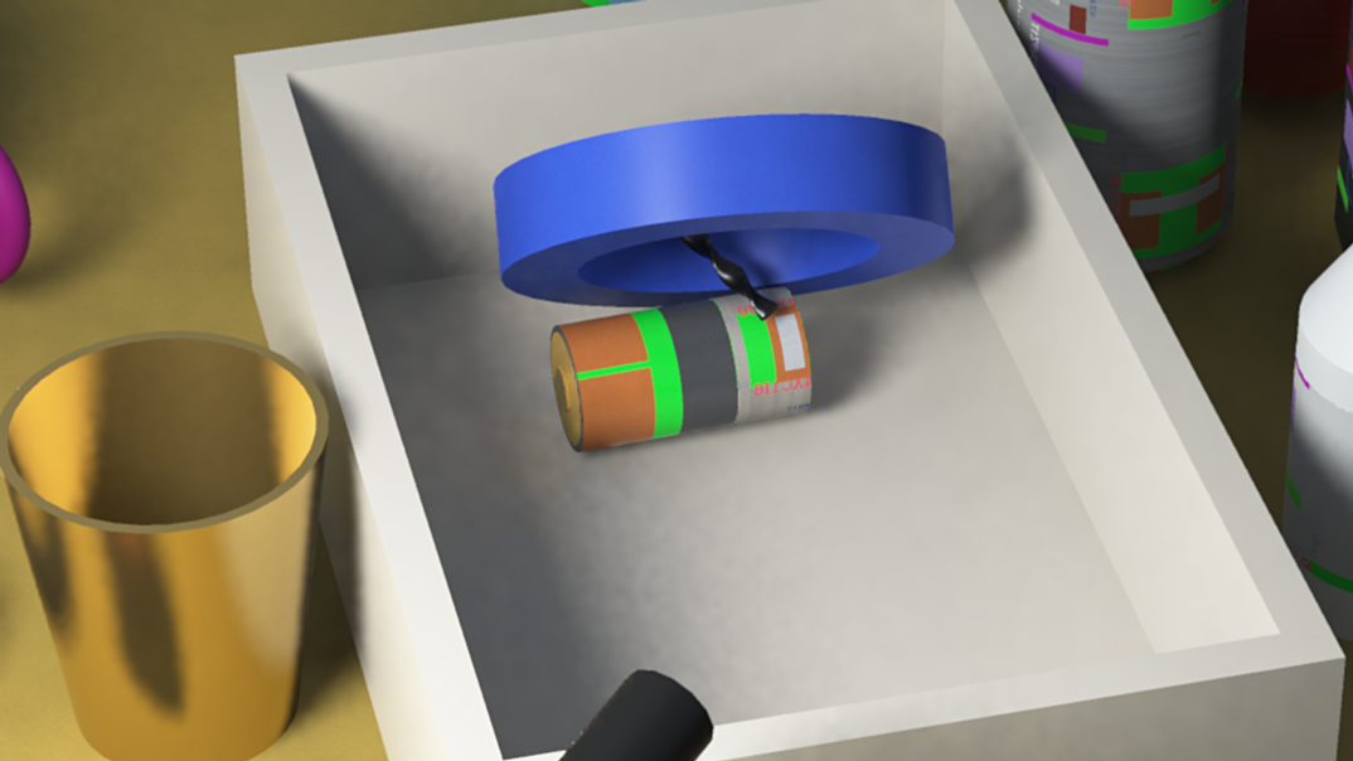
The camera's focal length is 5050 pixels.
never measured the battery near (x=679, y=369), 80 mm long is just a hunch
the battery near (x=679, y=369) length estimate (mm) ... 65
